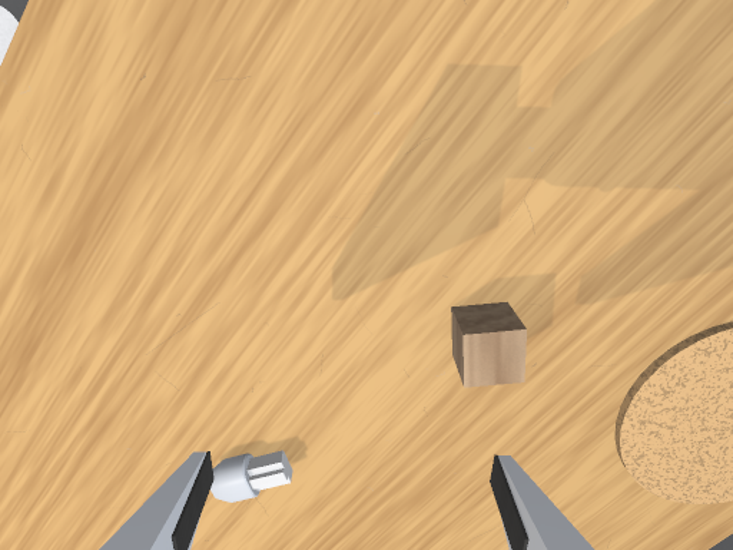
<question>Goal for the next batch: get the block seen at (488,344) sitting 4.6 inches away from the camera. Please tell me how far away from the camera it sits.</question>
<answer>5.9 inches</answer>
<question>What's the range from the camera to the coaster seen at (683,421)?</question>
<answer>7.2 inches</answer>
